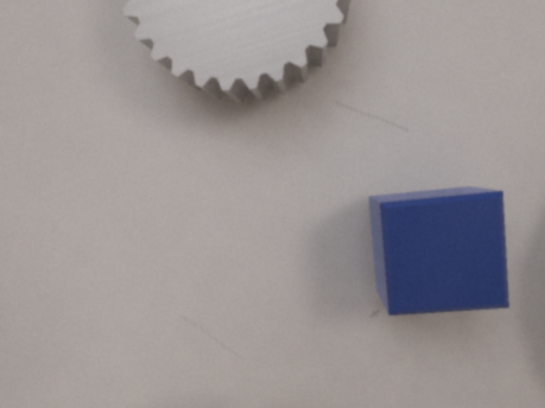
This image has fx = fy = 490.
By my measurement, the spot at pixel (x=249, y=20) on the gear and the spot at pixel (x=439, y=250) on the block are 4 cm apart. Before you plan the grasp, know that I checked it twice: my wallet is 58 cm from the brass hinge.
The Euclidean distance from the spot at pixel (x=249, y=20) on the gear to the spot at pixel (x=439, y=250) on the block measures 4 cm.
